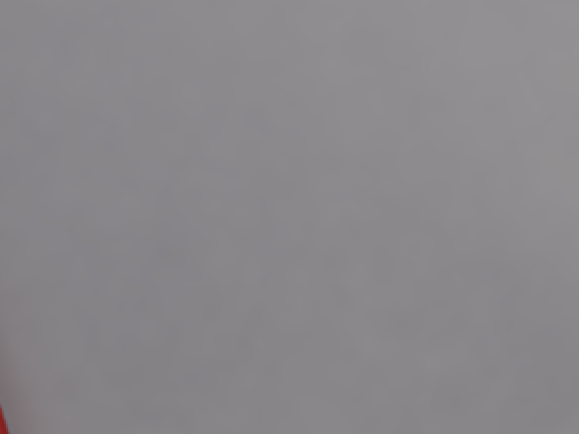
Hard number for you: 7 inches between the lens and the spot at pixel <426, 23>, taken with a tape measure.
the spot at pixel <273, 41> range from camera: 7 inches
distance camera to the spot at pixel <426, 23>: 7 inches
